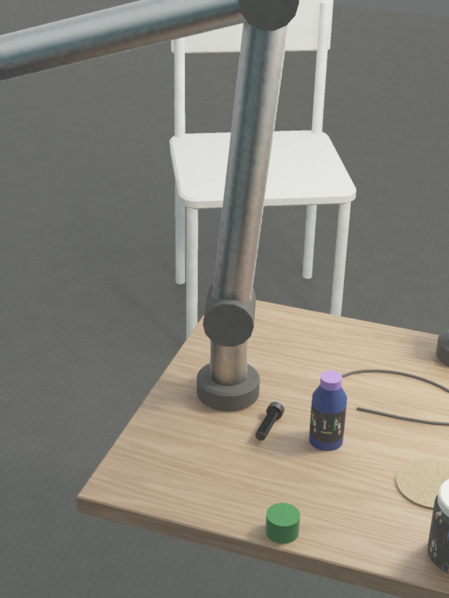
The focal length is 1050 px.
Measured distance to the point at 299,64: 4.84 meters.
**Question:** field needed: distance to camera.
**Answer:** 4.84 meters

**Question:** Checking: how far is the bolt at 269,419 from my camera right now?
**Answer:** 1.53 meters

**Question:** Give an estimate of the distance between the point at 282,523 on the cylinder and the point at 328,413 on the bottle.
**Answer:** 0.2 meters

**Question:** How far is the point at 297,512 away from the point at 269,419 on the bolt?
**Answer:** 0.21 meters

